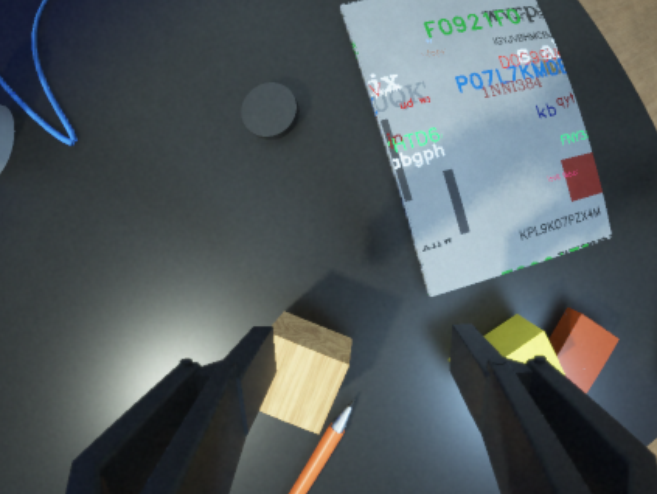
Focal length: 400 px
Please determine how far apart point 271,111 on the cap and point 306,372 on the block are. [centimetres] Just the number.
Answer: 14.8
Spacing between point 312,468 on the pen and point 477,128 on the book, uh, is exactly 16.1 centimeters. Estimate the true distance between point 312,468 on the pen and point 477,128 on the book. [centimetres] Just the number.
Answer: 16.1
